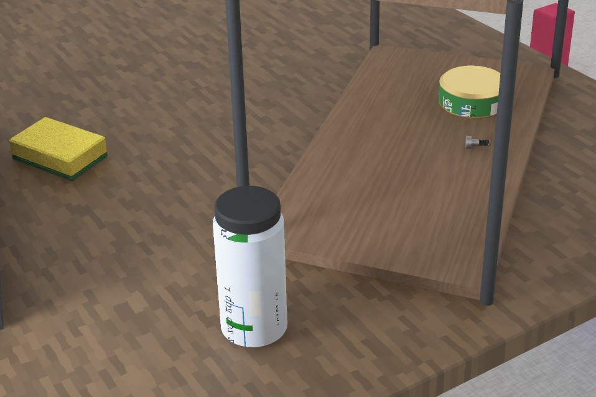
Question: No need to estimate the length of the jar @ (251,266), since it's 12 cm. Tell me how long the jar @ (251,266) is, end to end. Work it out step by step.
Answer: Physical size ≈ 12.0 cm, as given
No estimate is needed, so the answer is 12.0 cm.
